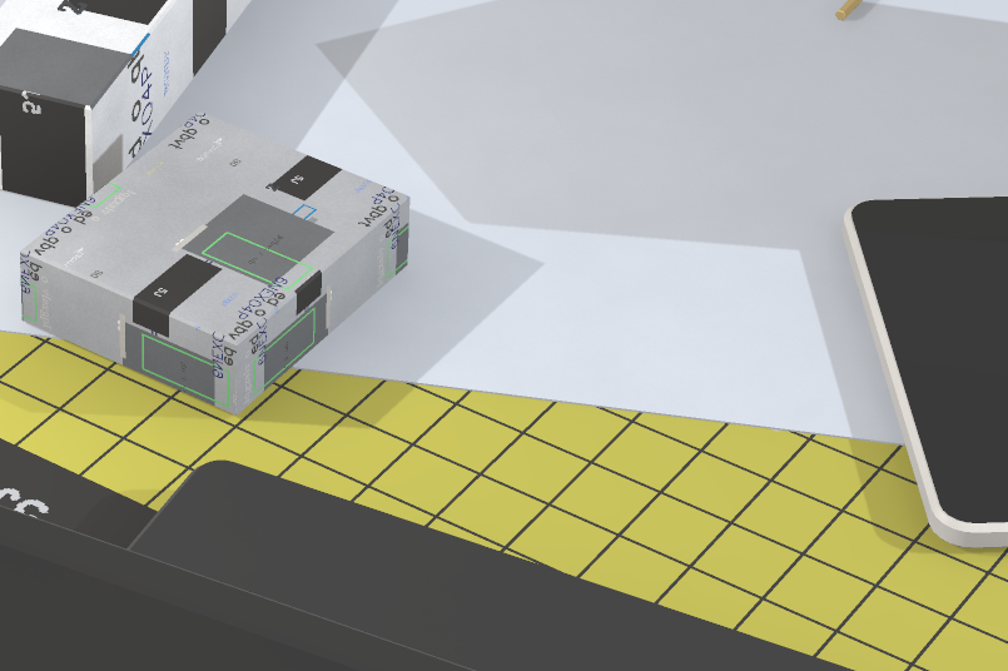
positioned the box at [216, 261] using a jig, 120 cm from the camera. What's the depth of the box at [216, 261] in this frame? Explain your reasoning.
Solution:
Distance ≈ 120.0 cm (as stated)
No estimate is needed, so the answer is 120.0 cm.
